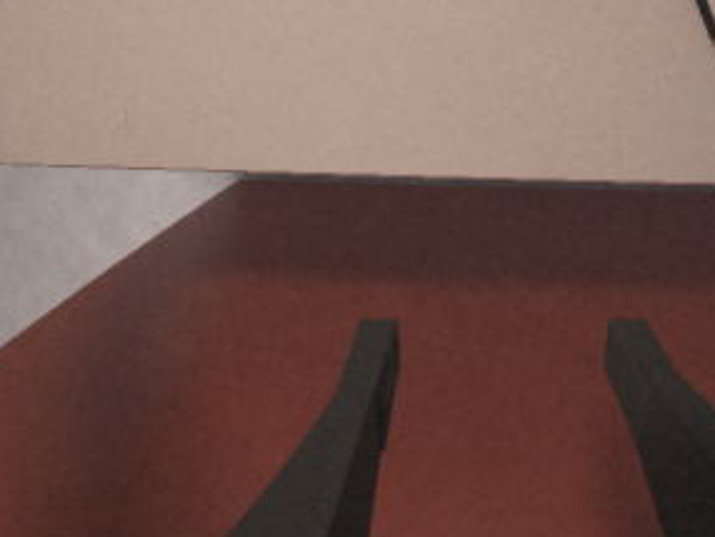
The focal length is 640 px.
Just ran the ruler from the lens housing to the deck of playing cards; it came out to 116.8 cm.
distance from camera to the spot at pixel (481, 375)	50.4 cm.
